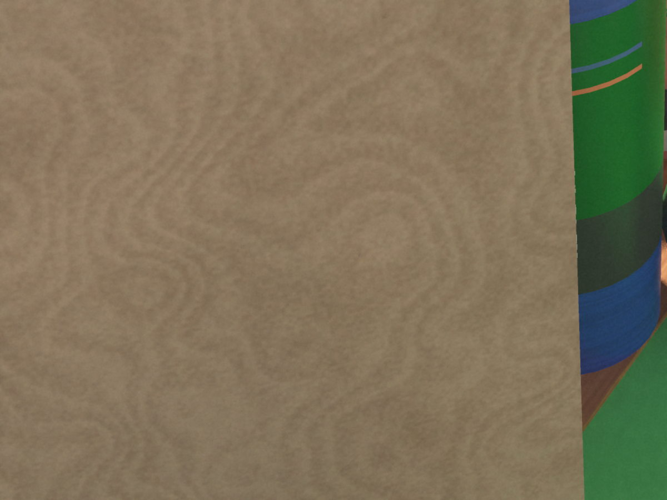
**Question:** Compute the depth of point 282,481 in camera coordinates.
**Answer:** About 357mm.

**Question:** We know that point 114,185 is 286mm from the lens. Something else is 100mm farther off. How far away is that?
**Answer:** 386mm.

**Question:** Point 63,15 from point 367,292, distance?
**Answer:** About 94mm.

